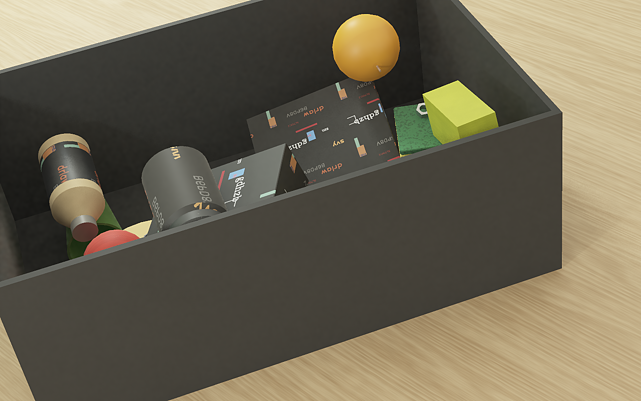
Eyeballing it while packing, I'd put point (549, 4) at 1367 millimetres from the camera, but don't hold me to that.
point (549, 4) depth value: 1801 millimetres
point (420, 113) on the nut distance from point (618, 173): 277 millimetres
